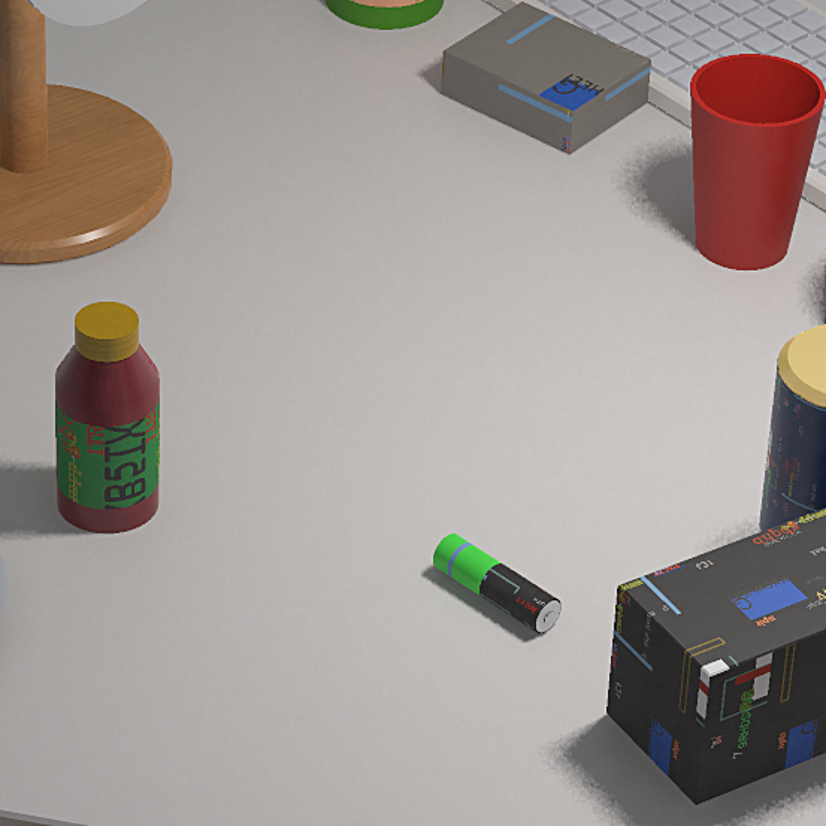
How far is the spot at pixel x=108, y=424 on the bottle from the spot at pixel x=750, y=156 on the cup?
38 cm.
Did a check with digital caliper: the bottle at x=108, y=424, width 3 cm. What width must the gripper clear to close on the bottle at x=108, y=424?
3 cm.
